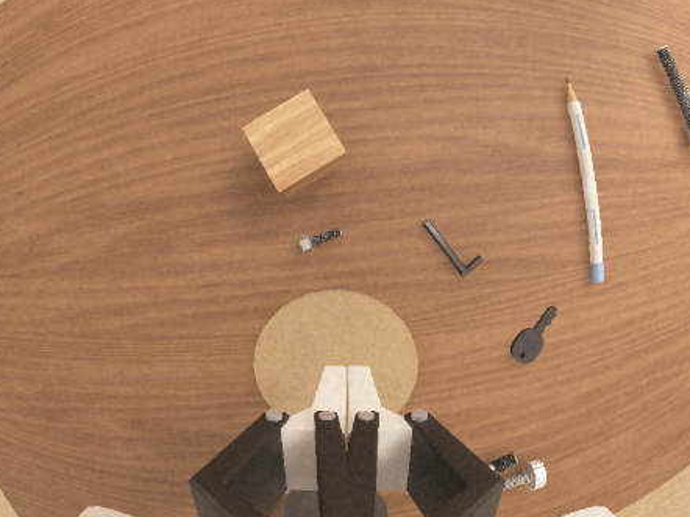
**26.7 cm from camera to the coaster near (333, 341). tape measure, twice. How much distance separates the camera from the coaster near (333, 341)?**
26.7 cm

